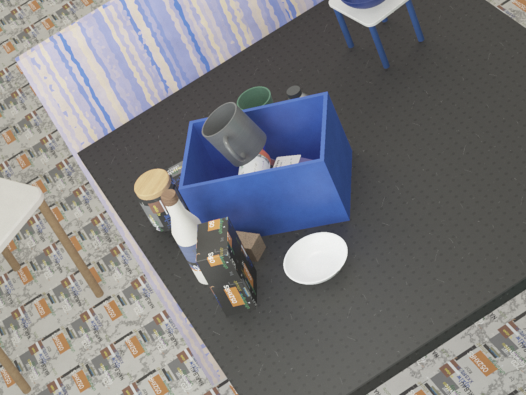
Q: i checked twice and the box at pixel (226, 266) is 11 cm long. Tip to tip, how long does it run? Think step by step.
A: Physical size ≈ 11.0 cm (from the question)
No estimate is needed, so the answer is 11.0 cm.
